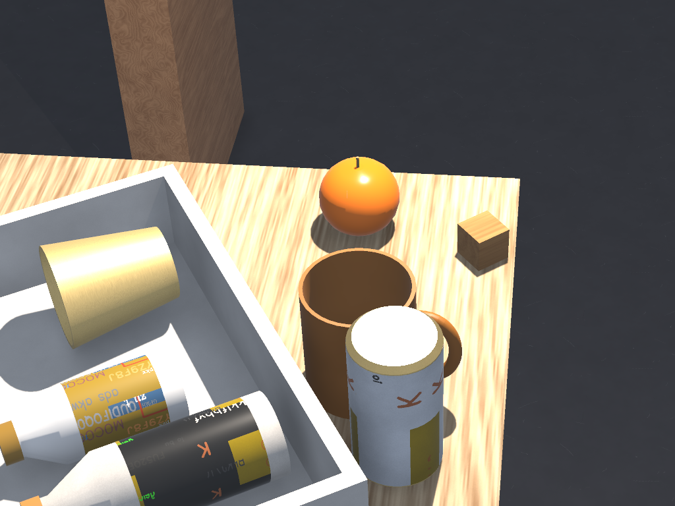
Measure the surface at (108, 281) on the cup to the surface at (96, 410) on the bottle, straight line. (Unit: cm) 12 cm
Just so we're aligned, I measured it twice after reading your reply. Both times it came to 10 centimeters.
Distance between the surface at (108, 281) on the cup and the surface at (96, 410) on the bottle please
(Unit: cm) 10 cm
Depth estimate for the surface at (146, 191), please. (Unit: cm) 96.6 cm
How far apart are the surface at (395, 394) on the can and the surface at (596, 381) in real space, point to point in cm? 114.5 cm
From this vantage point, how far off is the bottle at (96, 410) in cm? 82.5 cm
